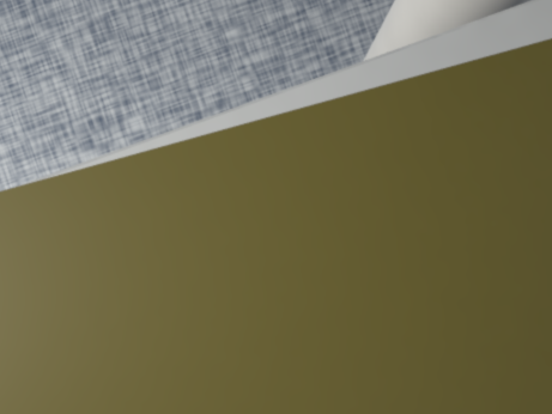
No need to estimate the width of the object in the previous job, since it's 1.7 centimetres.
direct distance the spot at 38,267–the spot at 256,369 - 14.3 centimetres
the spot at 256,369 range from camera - 33.7 centimetres
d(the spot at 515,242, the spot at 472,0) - 18.1 centimetres
